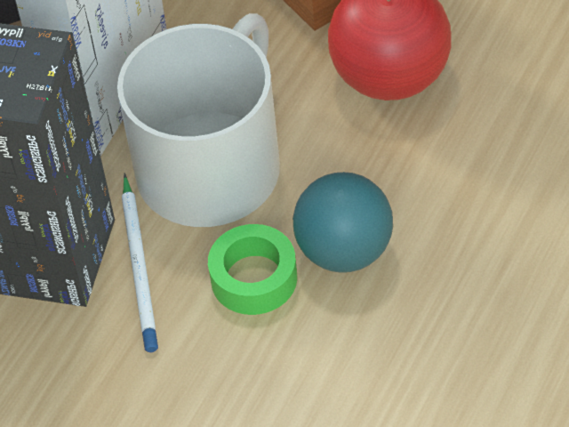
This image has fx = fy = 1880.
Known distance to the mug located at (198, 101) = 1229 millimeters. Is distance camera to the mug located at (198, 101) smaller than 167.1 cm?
Yes
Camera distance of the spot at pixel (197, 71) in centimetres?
120.5
